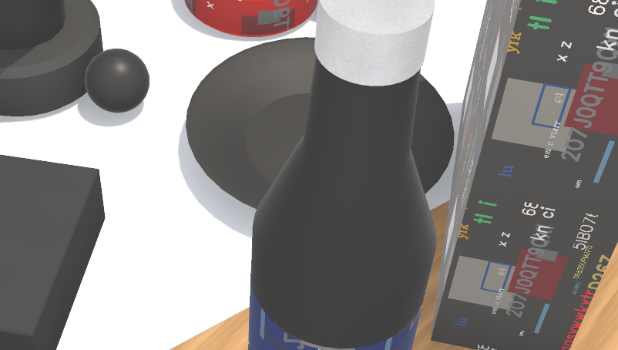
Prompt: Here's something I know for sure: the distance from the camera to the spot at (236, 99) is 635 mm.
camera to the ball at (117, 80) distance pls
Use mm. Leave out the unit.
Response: 609

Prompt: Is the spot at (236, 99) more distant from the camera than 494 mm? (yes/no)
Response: Yes.

